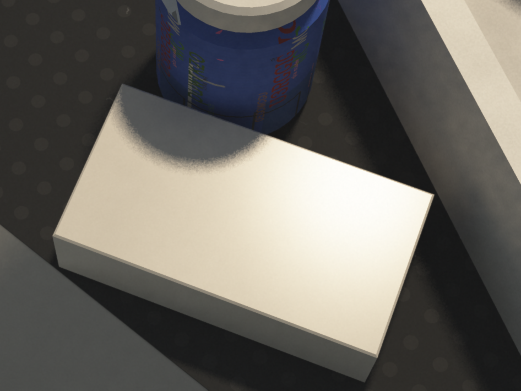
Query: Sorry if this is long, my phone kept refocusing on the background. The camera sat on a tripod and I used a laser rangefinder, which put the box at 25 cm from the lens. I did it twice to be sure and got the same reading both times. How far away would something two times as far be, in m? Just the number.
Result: 0.5
